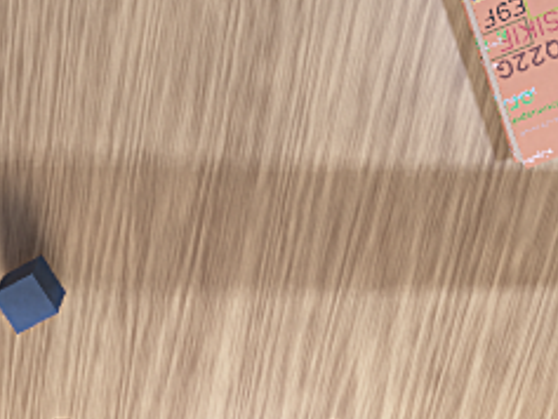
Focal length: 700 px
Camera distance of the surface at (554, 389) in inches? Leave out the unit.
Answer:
23.1
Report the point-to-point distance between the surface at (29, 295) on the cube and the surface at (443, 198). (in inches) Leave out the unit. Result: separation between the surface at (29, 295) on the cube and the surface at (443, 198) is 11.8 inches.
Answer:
11.8
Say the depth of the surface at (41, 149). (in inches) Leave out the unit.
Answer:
18.7
